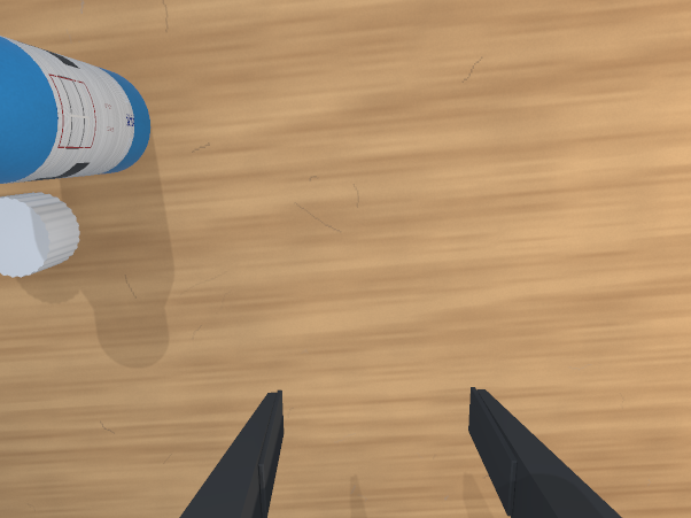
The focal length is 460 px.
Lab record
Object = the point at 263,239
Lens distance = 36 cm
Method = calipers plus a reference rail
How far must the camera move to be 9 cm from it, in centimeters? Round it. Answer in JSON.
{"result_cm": 27}
